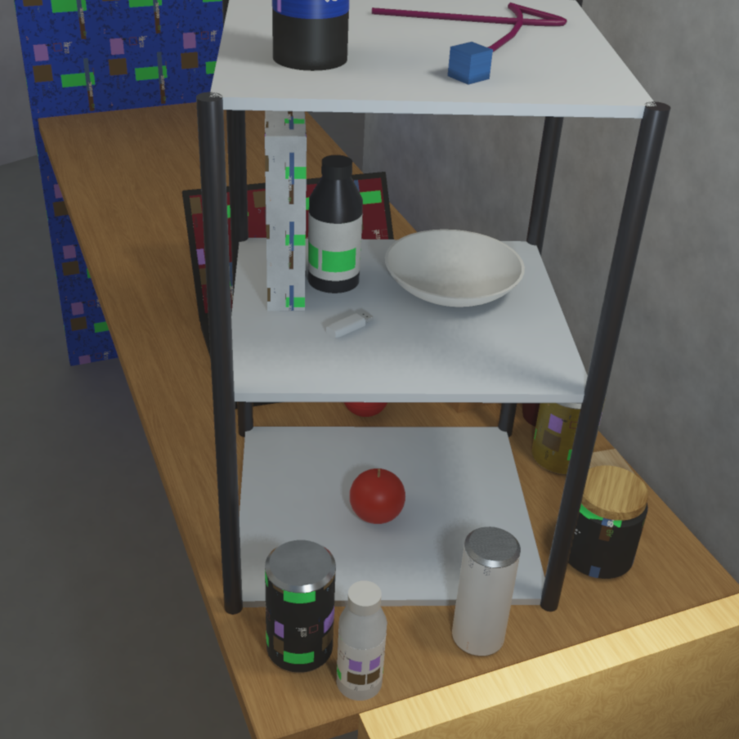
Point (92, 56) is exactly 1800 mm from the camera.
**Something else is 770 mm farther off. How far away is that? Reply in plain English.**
Going by the figure you gave, it's 2570 mm.

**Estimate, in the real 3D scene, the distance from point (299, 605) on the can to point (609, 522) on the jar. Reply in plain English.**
Straight line: 302 mm.

